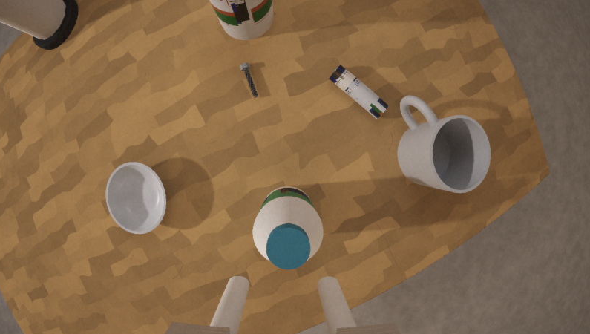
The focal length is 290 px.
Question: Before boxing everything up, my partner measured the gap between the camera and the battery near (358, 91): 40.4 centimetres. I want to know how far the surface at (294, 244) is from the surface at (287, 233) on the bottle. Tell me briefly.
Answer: Straight line: 1.2 centimetres.

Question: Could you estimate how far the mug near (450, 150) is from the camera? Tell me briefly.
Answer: 43.4 centimetres.

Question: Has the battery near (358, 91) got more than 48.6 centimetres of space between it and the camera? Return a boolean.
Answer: False

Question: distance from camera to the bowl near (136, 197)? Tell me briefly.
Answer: Depth: 42.2 centimetres.

